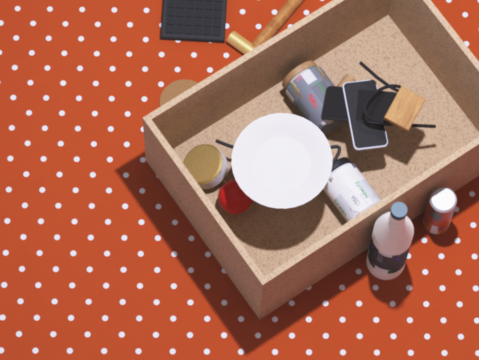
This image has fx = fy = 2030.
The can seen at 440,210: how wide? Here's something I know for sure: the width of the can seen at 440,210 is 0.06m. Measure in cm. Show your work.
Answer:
Actual size = 6.0 cm, as given
So the width is 6.0 cm.
